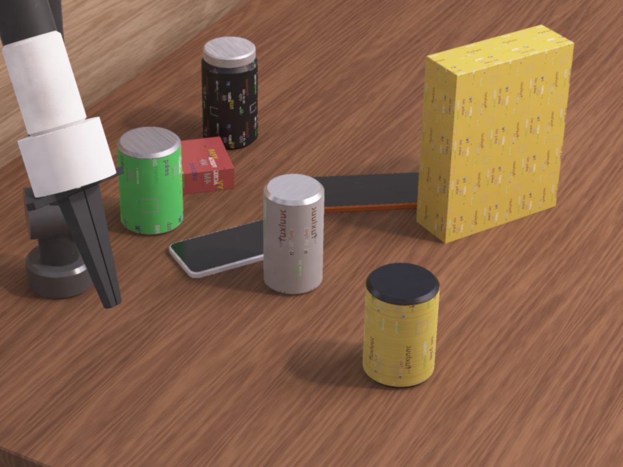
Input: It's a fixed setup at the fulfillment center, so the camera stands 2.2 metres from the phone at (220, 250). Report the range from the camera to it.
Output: 2.2 metres
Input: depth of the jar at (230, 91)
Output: 2.41 metres
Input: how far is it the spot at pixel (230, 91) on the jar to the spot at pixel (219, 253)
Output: 0.32 metres
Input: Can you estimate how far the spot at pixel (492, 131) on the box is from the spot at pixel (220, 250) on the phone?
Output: 0.41 metres
